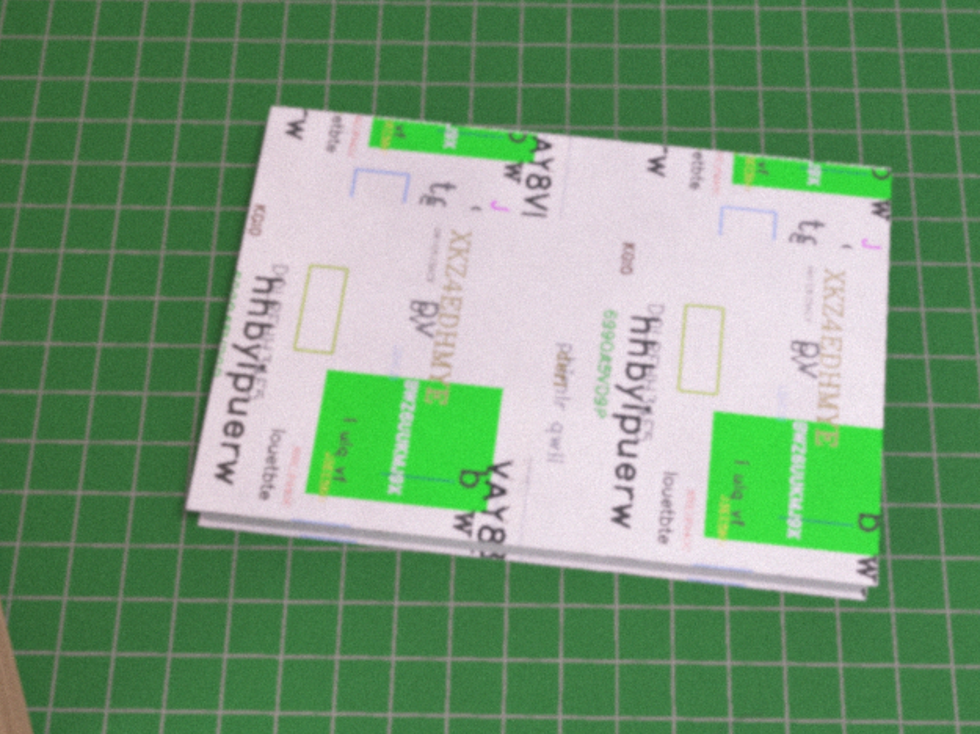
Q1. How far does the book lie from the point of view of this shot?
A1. ~17.6 inches

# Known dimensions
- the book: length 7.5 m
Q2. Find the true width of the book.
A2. ~5.2 inches

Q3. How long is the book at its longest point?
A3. That 7.5 m doesn't fit this picture. I'd estimate 7.5 inches.

